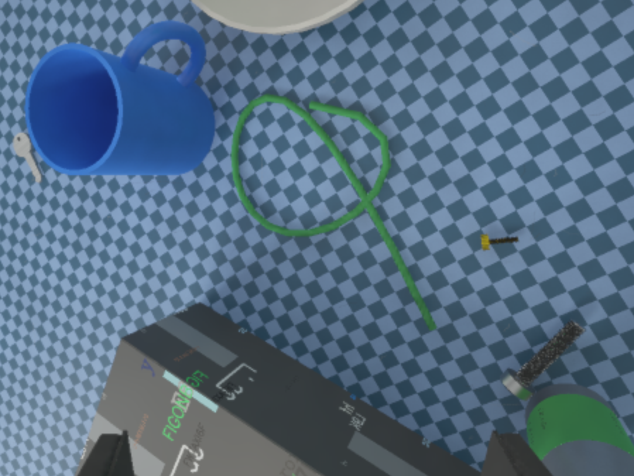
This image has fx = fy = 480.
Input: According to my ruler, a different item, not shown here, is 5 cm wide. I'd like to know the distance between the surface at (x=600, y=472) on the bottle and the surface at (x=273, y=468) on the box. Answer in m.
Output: About 0.152 metres.
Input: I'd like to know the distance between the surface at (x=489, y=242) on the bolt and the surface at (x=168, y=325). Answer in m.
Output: About 0.21 metres.
